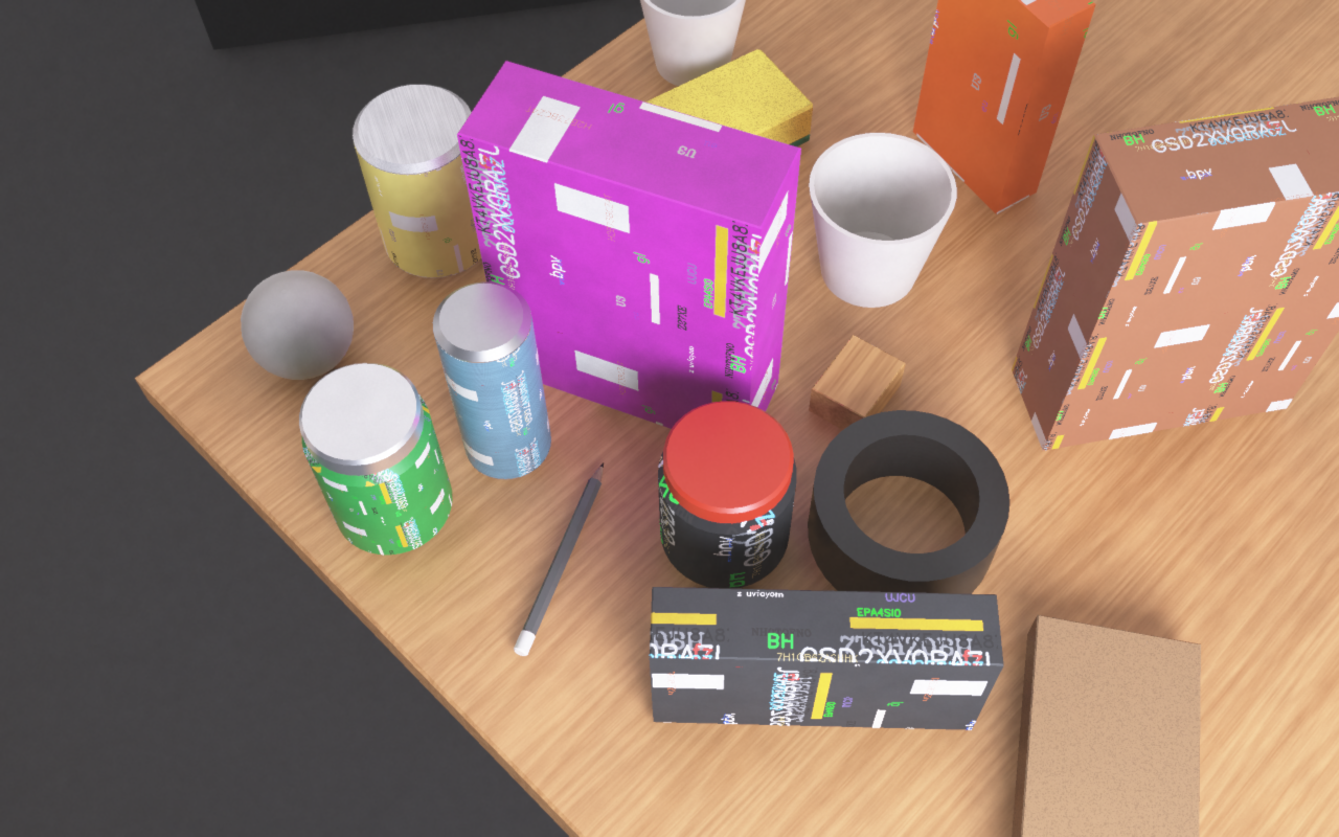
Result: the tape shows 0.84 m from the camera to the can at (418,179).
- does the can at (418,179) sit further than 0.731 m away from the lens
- Yes.
